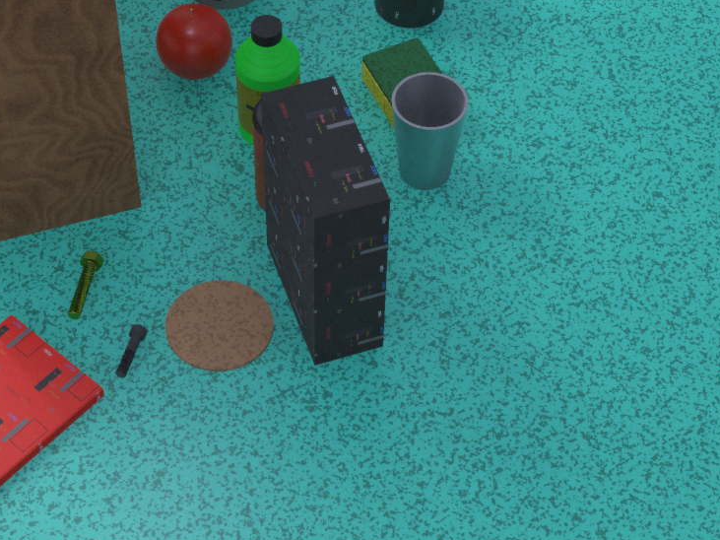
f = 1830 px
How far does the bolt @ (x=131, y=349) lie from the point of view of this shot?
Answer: Around 167 cm.
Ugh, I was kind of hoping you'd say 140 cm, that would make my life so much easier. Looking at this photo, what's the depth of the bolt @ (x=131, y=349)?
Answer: Around 167 cm.
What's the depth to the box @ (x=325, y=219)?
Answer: Around 150 cm.
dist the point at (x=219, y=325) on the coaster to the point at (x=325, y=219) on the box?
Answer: Around 24 cm.
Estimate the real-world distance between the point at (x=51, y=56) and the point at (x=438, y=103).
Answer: Around 40 cm.
